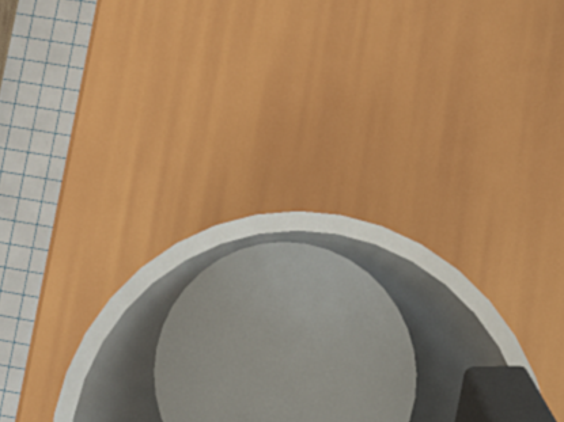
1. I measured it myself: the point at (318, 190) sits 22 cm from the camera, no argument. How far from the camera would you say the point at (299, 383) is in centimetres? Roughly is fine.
21 cm
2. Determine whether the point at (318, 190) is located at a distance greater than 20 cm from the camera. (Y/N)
Y
